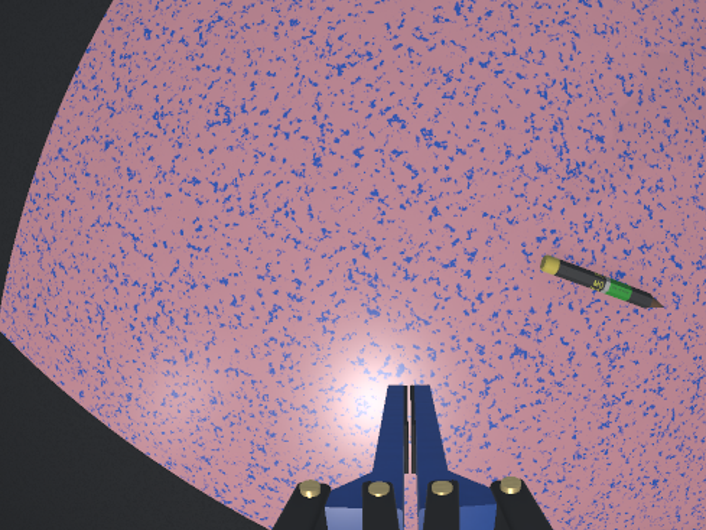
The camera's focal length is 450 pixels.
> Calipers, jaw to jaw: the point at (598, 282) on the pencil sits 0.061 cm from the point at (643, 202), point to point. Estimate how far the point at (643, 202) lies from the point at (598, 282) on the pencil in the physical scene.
That 0.061 cm doesn't fit this picture. I'd estimate 0.061 m.
